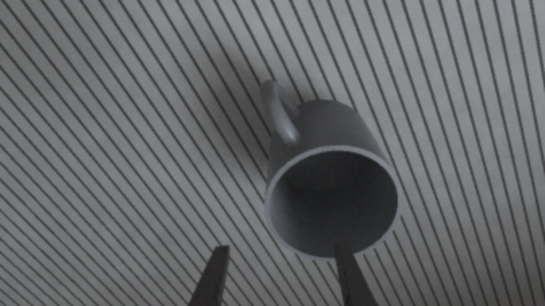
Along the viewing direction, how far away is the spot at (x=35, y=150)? 28.7 centimetres.
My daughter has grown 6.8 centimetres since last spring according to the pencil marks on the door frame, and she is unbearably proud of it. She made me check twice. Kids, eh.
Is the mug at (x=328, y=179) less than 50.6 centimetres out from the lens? Yes.
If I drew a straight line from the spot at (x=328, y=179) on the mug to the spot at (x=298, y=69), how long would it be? 9.4 centimetres.
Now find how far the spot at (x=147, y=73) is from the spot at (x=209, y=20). 6 centimetres.
